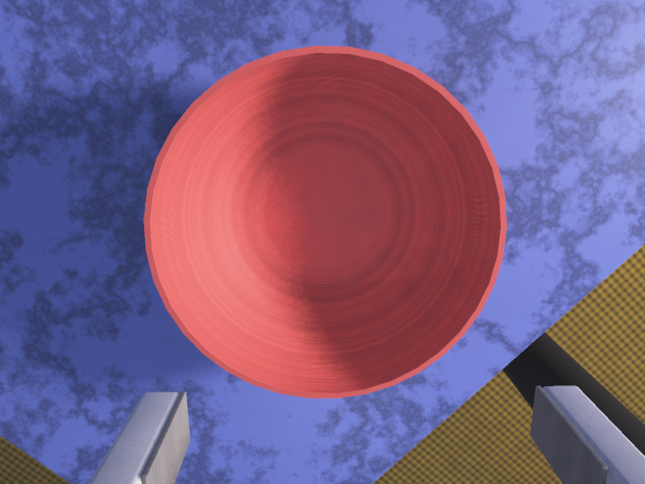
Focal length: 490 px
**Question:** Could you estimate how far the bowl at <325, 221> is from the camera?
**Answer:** 300 millimeters

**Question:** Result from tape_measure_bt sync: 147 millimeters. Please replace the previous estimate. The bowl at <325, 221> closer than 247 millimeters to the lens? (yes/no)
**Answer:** yes

